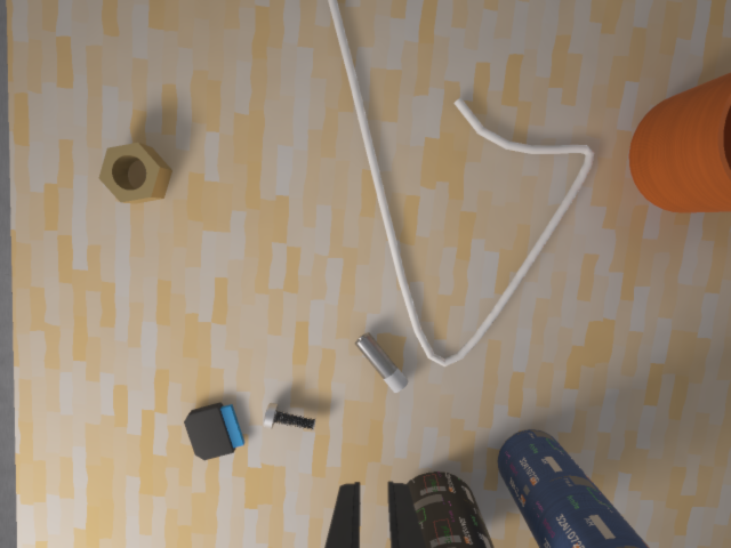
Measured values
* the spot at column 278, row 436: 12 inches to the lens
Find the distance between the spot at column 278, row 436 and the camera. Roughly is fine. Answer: 12 inches
